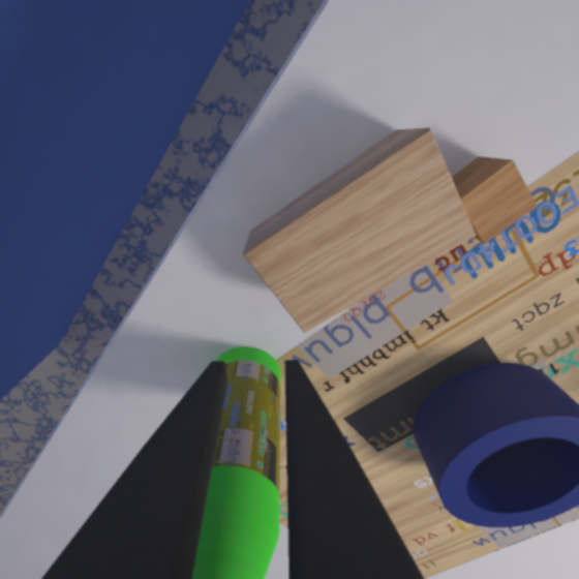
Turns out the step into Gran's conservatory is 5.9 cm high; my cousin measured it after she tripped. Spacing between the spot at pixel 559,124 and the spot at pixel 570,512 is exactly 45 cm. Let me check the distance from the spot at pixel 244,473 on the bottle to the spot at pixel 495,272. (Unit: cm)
approx. 22.8 cm
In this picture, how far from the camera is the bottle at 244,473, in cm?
approx. 17.3 cm
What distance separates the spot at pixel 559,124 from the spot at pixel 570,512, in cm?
45 cm
